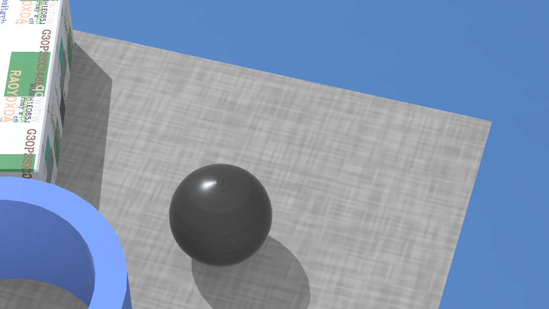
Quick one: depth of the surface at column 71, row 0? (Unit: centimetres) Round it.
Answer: Close to 165 cm.
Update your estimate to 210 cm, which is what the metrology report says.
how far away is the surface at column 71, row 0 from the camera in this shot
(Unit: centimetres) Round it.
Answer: I'll go with the given 210 cm.
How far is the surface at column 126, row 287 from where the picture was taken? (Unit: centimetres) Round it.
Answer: That's 66 cm.
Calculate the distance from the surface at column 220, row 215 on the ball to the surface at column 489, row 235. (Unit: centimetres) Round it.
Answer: It comes to 116 cm.
